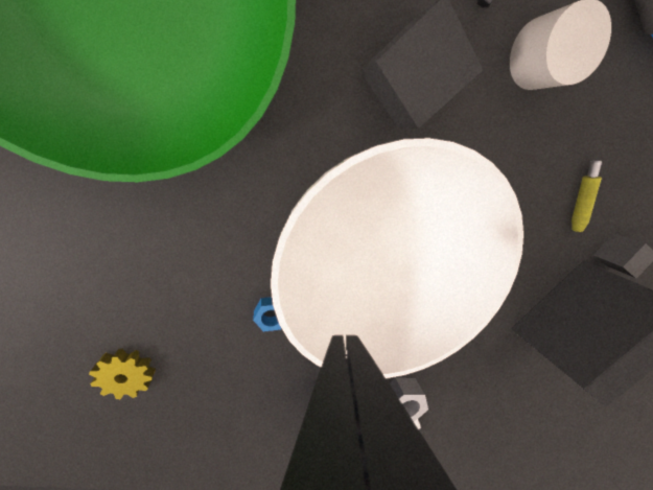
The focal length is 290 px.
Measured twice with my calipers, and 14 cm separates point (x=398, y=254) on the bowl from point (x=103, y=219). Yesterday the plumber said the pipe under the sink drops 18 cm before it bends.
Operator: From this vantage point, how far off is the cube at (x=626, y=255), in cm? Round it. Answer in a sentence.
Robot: The depth is 18 cm.
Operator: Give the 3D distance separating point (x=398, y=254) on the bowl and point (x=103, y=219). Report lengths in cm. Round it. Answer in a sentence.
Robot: The stated value is 14 cm.
